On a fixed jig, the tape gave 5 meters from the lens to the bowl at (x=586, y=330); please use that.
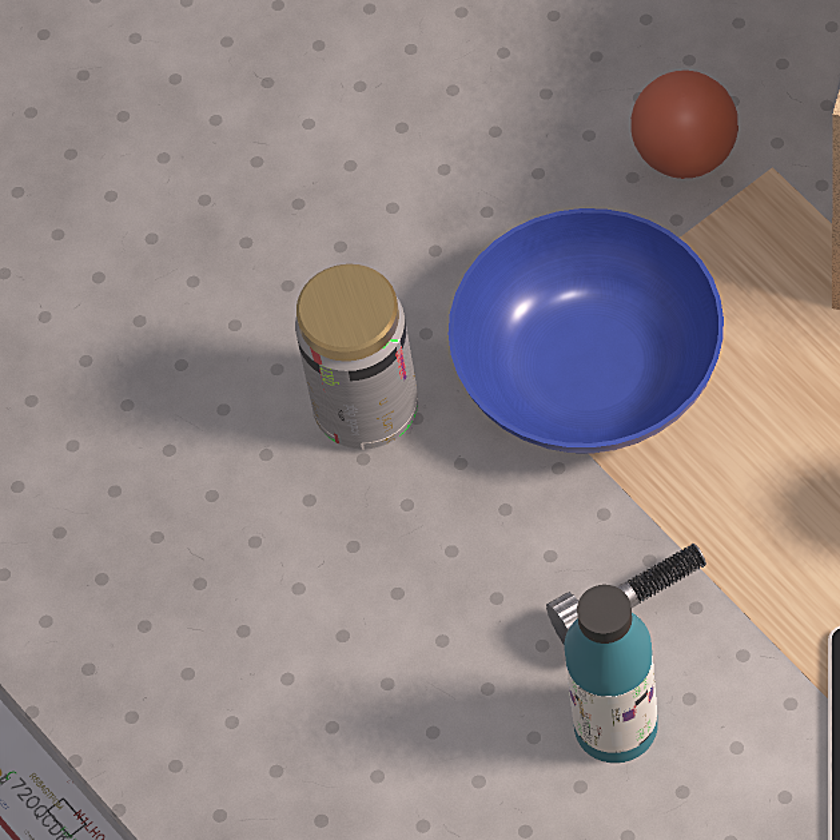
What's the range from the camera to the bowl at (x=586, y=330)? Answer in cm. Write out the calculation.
Depth = 500.0 cm (your figure)
There's nothing to calculate: the depth is 500.0 cm.
